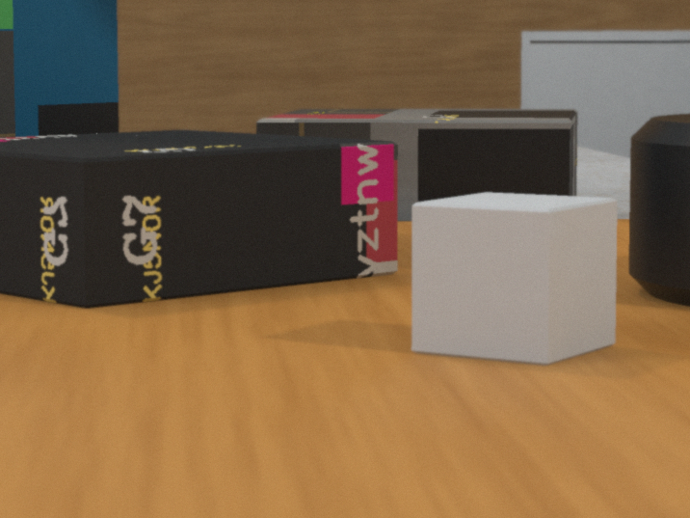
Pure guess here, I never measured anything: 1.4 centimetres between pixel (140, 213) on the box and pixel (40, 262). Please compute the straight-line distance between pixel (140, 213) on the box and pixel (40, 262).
2.2 centimetres
